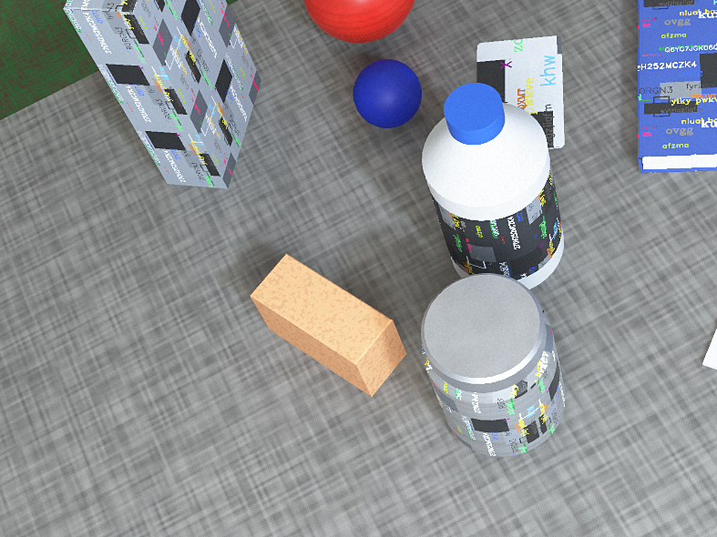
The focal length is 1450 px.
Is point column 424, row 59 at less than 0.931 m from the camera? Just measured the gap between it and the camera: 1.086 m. No
